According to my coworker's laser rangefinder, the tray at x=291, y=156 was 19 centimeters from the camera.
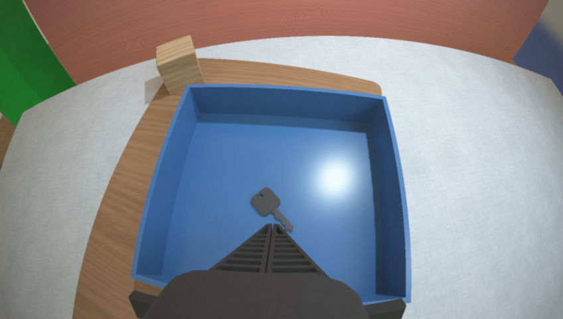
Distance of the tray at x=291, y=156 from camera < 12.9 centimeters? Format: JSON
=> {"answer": false}
